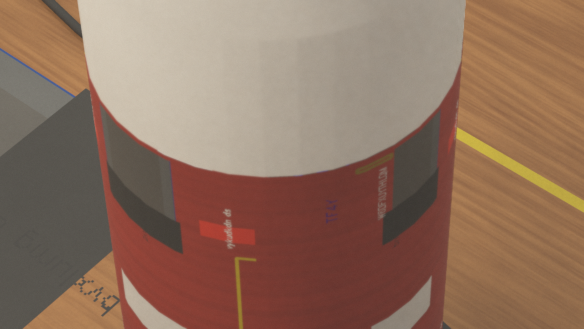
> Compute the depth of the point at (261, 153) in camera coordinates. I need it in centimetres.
34.2 cm
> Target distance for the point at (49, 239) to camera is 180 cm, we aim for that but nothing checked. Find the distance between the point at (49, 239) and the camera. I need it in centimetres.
53.1 cm
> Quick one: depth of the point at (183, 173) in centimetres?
35.2 cm
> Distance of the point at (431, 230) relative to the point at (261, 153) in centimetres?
5.8 cm
